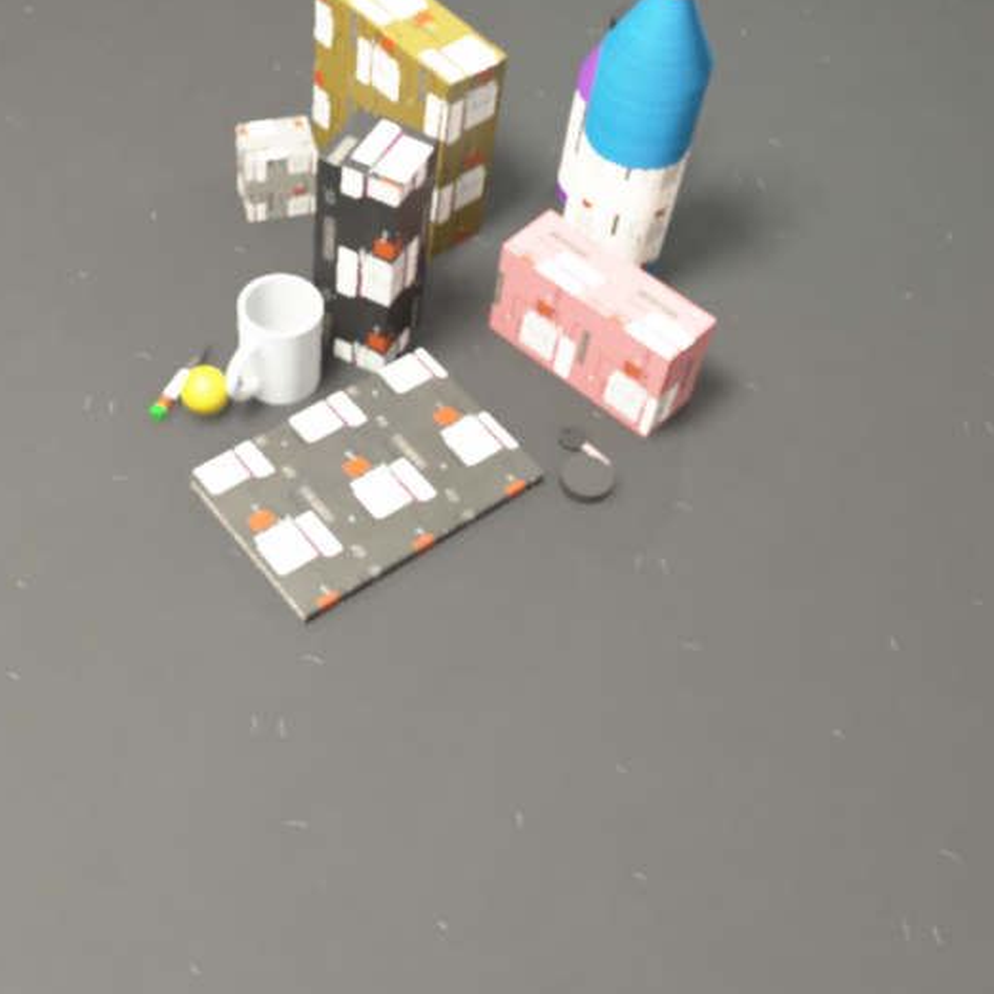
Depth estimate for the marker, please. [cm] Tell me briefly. Roughly 123.3 centimeters.
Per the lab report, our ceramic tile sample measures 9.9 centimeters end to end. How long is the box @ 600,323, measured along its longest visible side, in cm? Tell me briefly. It's about 18.9 centimeters long.
